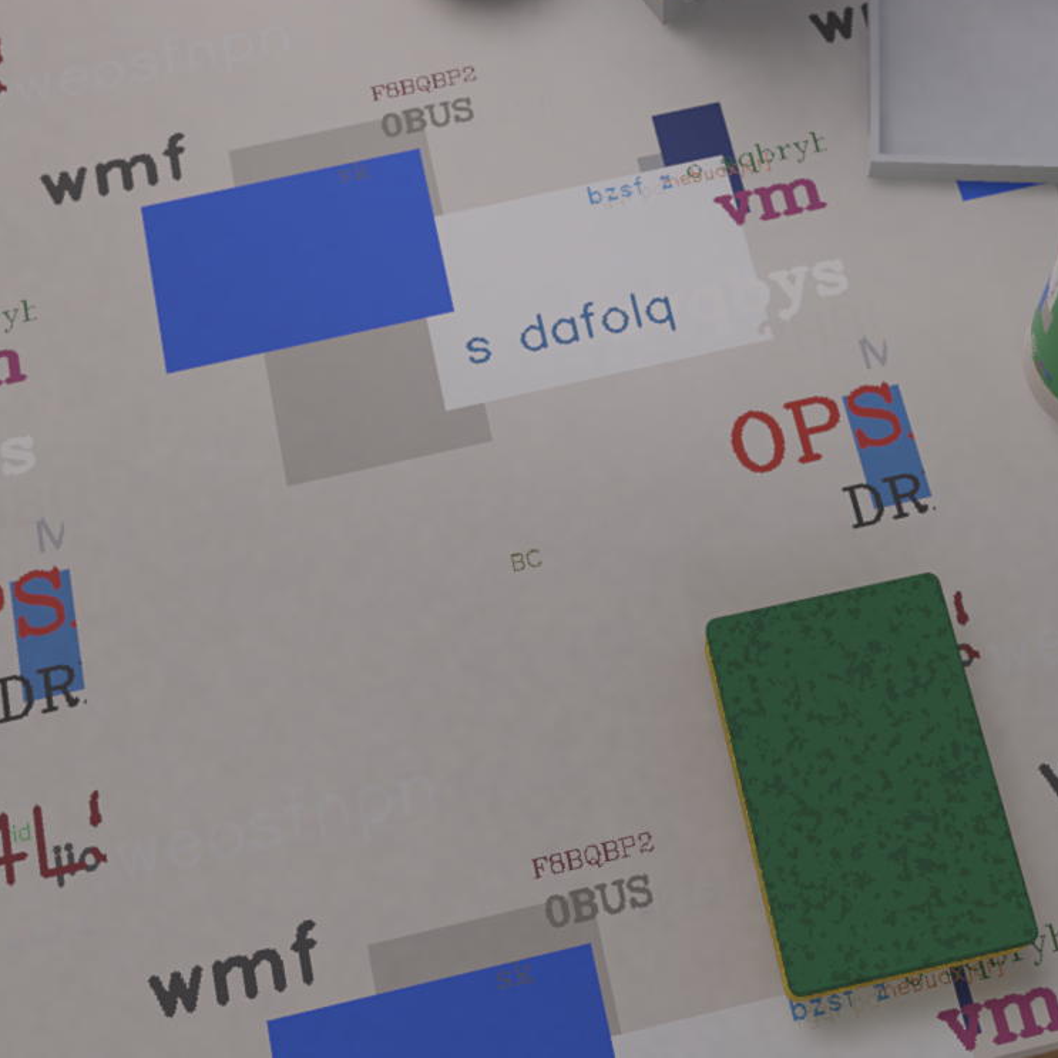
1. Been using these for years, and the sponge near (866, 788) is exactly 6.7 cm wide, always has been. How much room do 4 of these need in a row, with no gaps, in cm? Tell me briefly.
It works out to 26.8 cm.
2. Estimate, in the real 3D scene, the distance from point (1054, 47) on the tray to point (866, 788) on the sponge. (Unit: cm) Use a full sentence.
The direct distance between point (1054, 47) on the tray and point (866, 788) on the sponge works out to 25 cm.
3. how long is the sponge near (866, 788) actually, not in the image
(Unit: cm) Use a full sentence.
The overall length of the sponge near (866, 788) works out to 10.2 cm.
